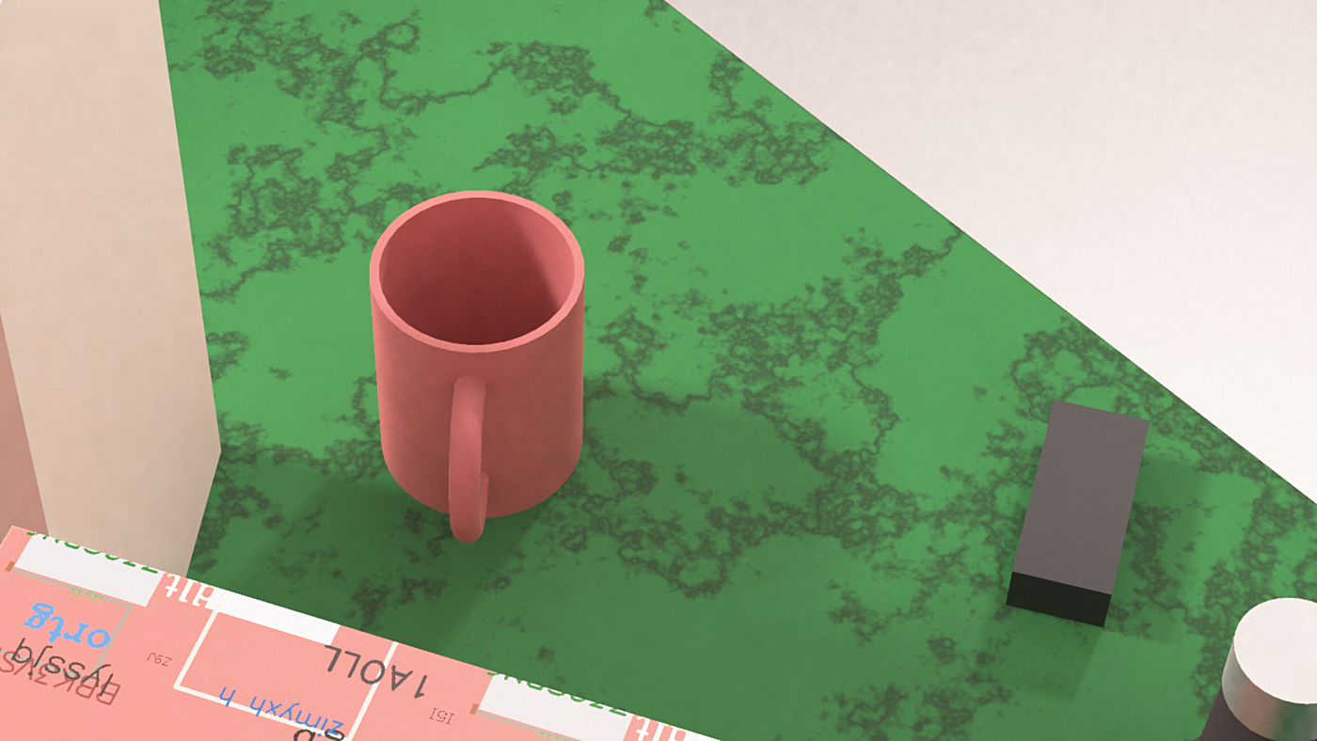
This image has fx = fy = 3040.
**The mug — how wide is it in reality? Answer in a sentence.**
It measures about 2.6 inches.

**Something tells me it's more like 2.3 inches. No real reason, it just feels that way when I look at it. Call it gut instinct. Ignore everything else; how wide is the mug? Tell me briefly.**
2.6 inches or so.

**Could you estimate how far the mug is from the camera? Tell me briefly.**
37.7 inches.

